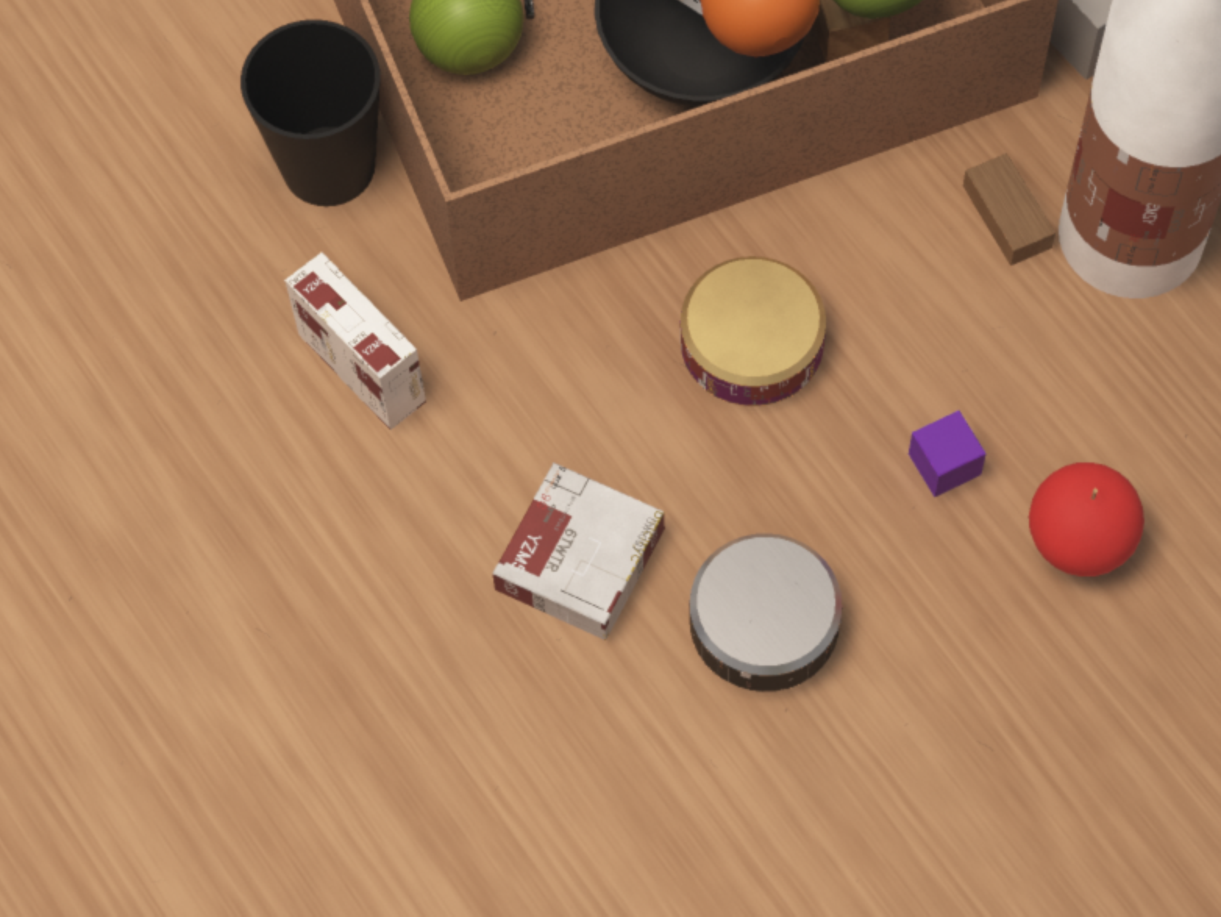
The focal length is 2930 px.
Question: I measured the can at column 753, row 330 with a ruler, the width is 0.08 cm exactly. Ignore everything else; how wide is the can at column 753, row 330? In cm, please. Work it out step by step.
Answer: 0.08 cm can't be right, so I'll go by the picture.
Depth ≈ 170.4 cm
Endpoints: (681, 331), (825, 331)
Size in the image = 825 - 681 = 144 px
Actual size = depth · size in the image / focal length = 170.4 · 144 / 2930 = 8.4 cm
